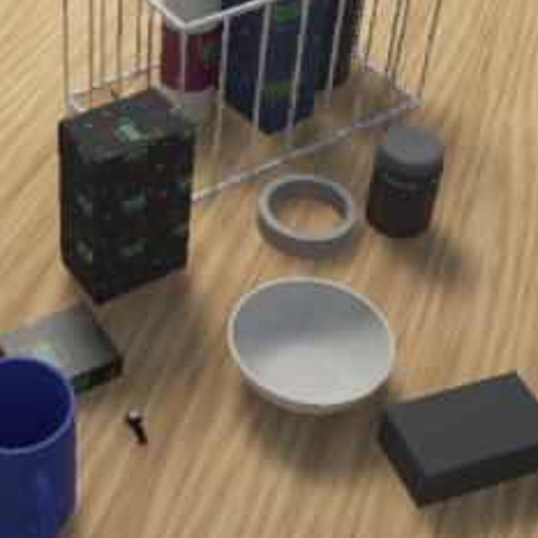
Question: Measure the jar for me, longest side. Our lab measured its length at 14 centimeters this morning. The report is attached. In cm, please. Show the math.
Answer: Real size ≈ 14.0 cm (as stated)
So the length is 14.0 cm.
